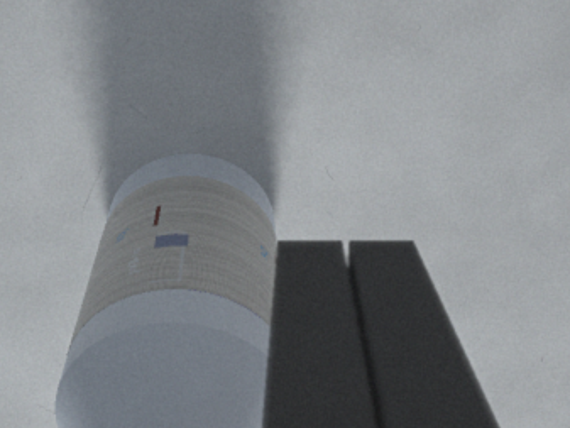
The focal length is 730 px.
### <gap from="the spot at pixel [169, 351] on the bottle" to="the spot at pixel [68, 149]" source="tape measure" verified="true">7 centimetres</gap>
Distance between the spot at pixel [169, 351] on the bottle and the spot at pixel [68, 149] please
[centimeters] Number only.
7

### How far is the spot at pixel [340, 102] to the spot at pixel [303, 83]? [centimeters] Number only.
1

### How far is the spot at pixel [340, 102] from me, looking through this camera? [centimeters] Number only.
16

